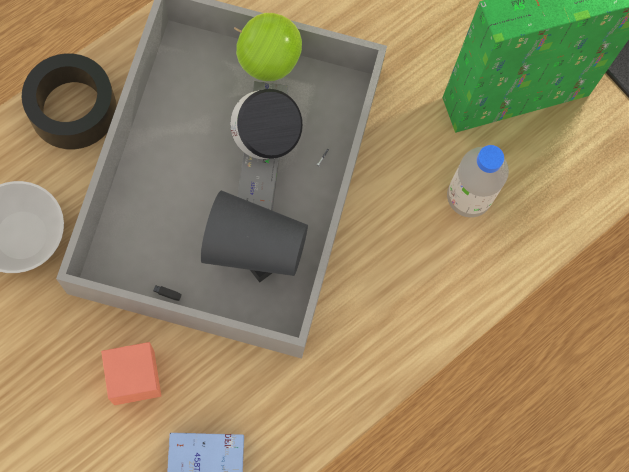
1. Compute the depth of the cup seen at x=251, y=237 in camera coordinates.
Around 1.25 metres
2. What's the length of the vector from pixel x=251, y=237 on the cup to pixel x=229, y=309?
Around 0.13 metres
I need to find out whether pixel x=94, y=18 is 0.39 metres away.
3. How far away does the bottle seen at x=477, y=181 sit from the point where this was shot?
Around 1.29 metres
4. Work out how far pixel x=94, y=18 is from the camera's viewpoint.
Around 2.17 metres
